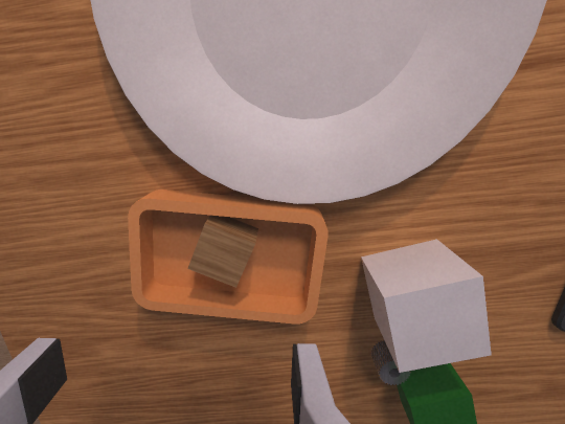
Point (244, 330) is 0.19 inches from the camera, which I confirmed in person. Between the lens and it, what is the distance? 0.19 inches can't be right. It looks like about 10.7 inches.
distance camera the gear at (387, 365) 10 inches
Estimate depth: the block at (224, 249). 8.4 inches
